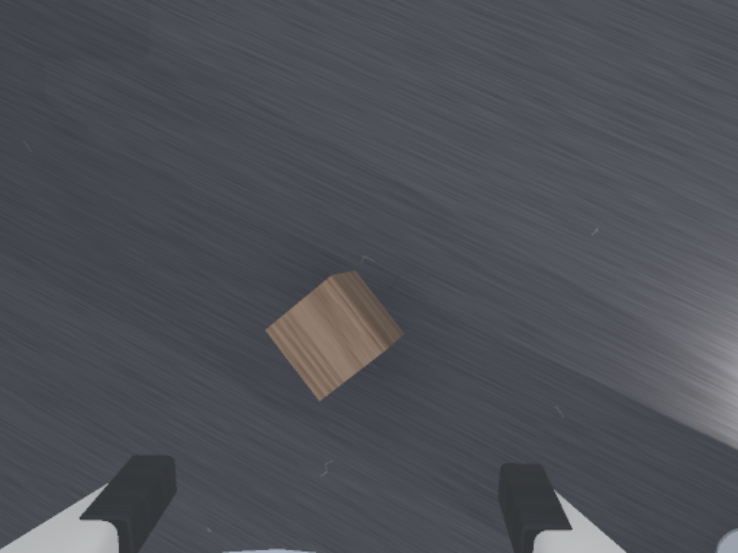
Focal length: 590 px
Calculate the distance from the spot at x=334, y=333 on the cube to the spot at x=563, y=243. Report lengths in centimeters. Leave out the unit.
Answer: 9
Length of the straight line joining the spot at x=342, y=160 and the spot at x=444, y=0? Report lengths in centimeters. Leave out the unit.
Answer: 6.9
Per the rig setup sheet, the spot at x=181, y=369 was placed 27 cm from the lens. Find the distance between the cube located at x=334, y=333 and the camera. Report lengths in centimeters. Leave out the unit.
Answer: 21.7
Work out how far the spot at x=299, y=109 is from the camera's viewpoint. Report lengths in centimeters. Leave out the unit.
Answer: 25
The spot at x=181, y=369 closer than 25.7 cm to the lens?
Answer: no
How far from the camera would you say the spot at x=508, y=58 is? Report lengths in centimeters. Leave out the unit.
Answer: 22.9
